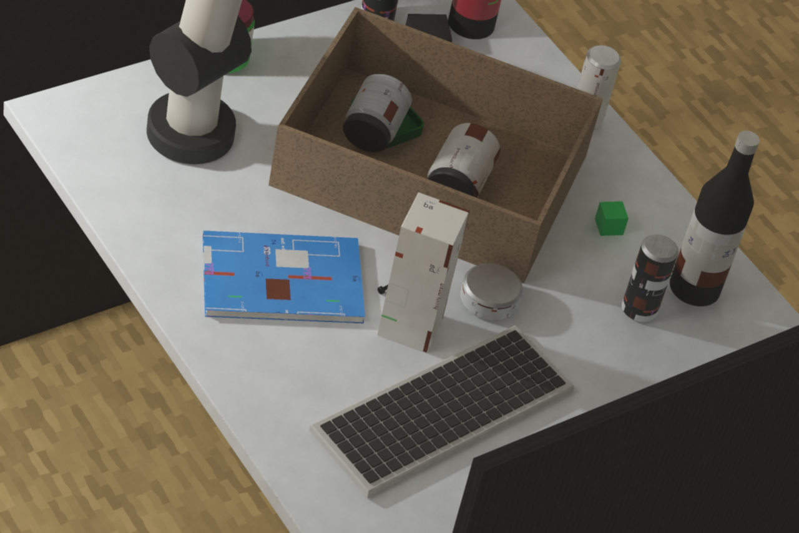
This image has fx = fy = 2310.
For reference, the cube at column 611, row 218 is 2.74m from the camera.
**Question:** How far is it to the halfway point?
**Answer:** 1.37m

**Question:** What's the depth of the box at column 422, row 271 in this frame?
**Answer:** Approximately 2.5m

